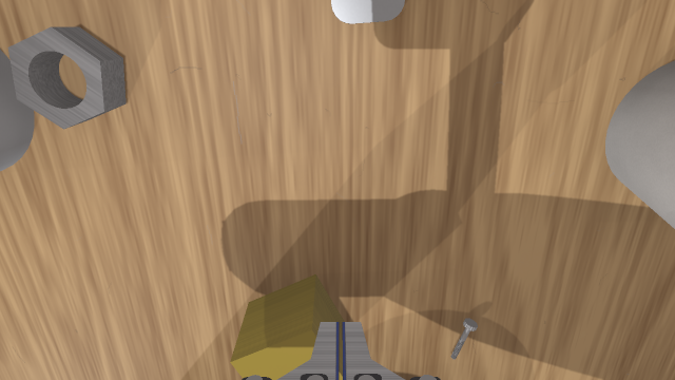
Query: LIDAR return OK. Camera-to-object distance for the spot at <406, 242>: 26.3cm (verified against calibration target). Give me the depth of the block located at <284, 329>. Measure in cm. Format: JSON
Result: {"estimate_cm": 23.3}
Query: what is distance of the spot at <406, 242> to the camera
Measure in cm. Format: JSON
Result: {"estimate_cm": 26.3}
